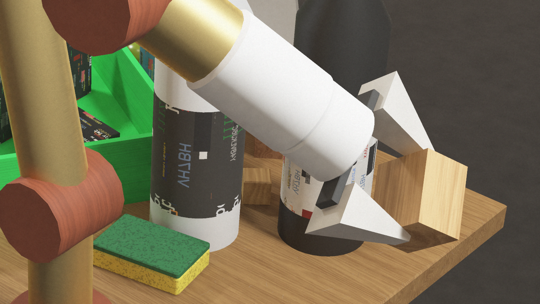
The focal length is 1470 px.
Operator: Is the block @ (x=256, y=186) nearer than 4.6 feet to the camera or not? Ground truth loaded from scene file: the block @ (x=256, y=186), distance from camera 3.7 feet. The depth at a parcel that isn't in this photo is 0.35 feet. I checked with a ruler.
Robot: Yes.
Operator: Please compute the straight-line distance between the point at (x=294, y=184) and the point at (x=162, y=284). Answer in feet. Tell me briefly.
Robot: Straight line: 0.4 feet.
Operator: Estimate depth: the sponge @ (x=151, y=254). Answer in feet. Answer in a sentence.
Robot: The depth is 3.4 feet.
